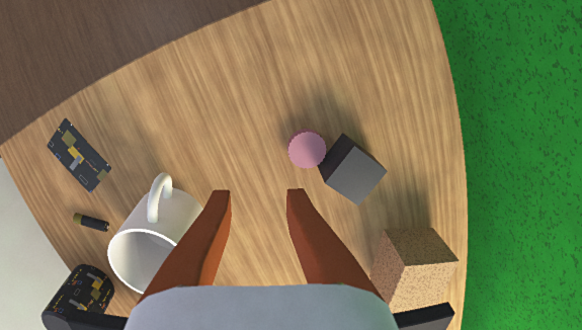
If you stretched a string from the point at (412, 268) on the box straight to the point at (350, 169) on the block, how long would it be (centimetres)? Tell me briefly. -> About 13.6 cm.
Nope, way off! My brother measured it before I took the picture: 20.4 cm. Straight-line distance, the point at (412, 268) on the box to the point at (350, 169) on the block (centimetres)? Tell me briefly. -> 20.4 cm, as you mentioned.
